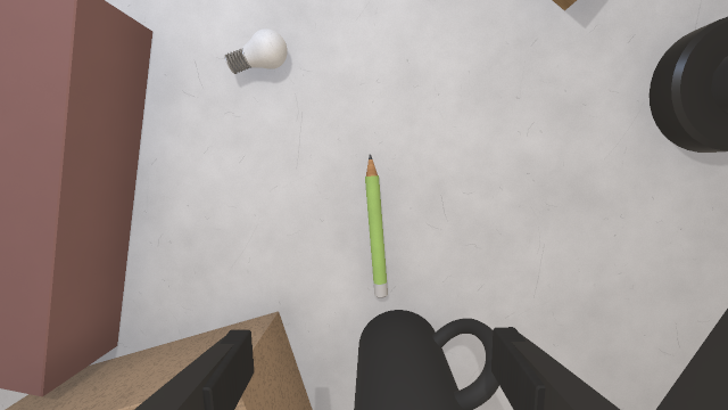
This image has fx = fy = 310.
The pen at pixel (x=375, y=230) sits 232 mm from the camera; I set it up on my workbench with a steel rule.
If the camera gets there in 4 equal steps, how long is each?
58 mm.
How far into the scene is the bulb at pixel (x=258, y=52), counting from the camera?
Around 209 mm.
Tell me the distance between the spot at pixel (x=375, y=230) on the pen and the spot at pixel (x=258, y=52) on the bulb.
Around 147 mm.
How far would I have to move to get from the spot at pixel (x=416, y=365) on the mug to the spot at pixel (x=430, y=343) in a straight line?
Around 35 mm.
